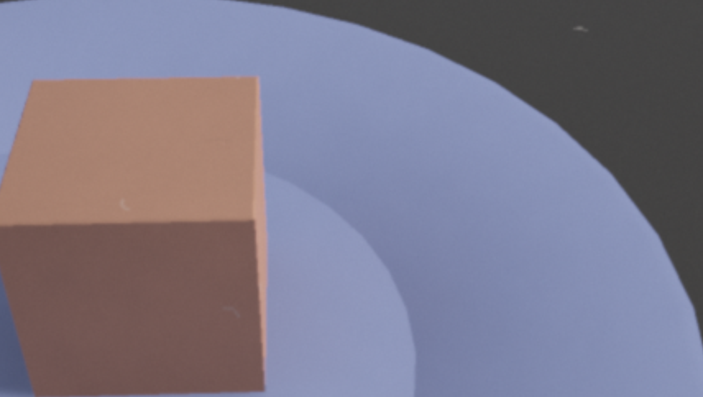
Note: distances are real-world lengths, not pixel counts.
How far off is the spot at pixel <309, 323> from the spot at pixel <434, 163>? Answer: 5 cm.
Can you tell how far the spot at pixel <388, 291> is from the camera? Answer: 21.4 cm.
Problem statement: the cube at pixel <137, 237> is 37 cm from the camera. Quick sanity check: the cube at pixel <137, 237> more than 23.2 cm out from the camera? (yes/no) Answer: Yes.
